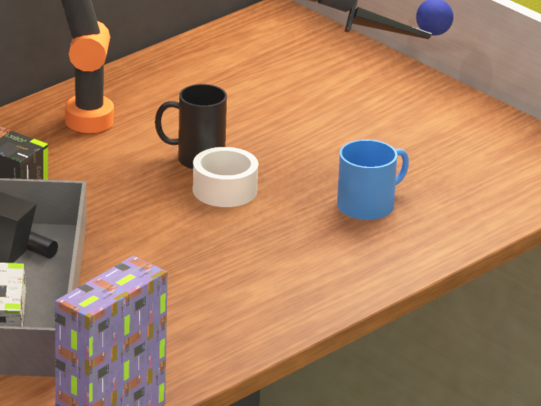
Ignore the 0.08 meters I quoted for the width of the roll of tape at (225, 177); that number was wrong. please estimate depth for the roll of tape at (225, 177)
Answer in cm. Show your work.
Physical size ≈ 9.5 cm
Edge pixels: (193, 177), (257, 177)
Apparent size = 257 − 193 = 64 px
Focal length ≈ 2910 px
Depth = focal length × physical size / apparent size = 2910 × 9.5 / 64 = 432.0 cm
